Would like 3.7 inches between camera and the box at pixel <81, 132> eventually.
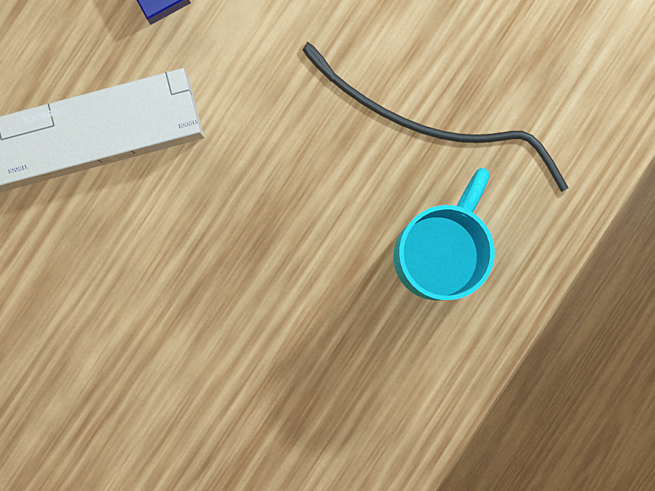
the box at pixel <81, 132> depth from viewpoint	39.8 inches
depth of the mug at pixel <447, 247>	40.9 inches
